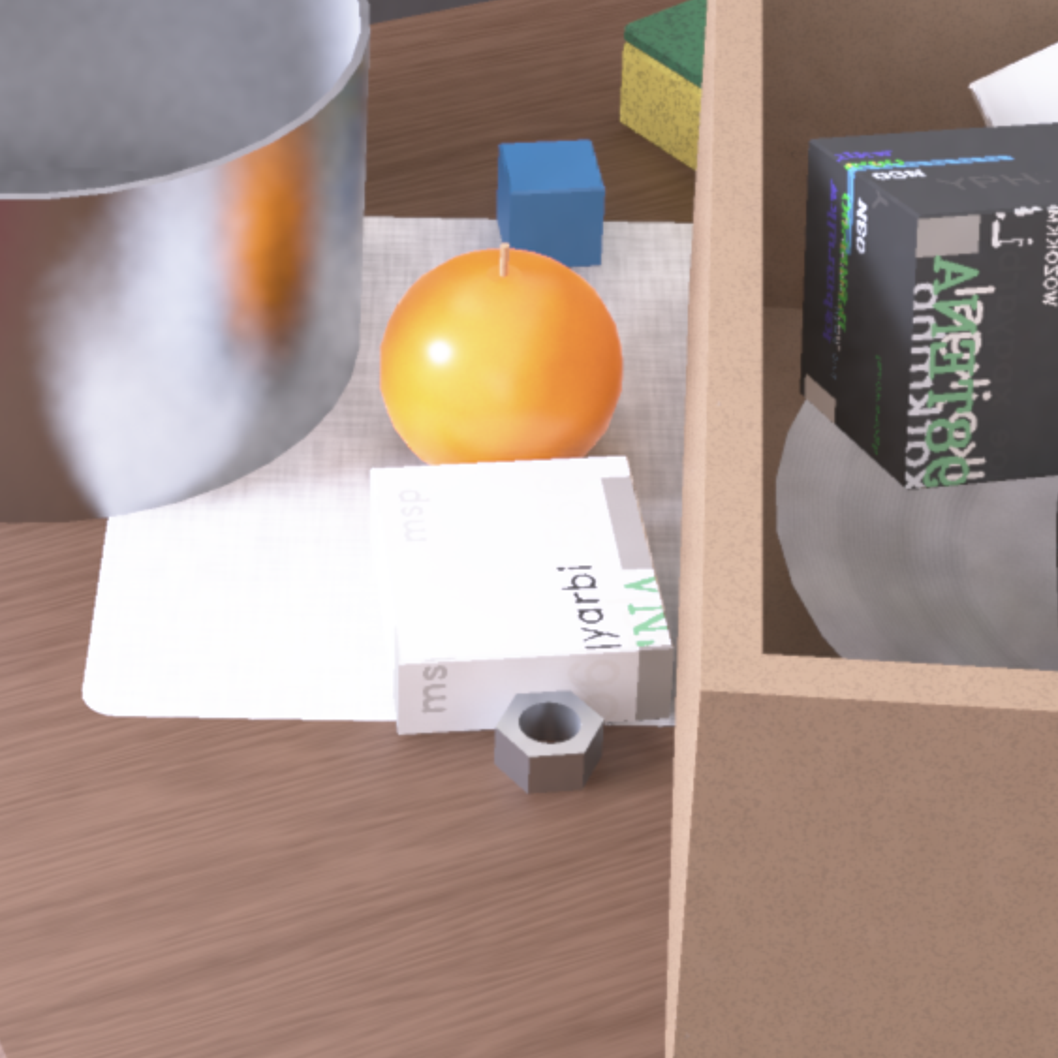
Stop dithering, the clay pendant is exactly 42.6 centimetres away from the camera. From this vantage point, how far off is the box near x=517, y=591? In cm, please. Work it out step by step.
True size ≈ 7.7 cm
Edge pixels: (380, 602), (658, 585)
Size in the image = √((658 - 380)² + (602 - 585)²) = 279 px
Focal length ≈ 3490 px
Distance = focal length · true size / size in the image = 3490 · 7.7 / 279 = 96.3 cm
